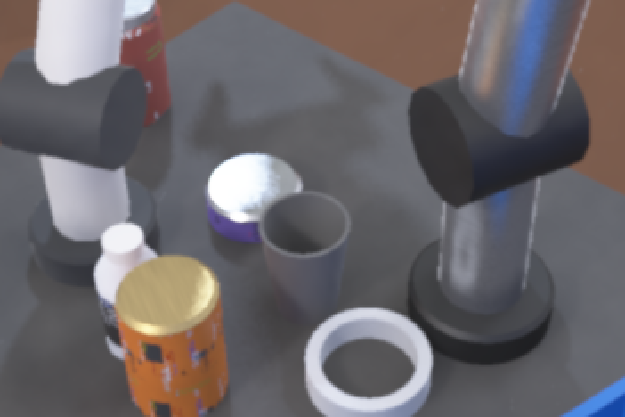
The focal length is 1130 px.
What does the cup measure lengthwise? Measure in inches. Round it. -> Around 4 inches, longest side.
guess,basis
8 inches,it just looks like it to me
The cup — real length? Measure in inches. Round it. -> close to 4 inches
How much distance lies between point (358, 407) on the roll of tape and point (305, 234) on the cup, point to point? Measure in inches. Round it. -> It's about 6 inches.
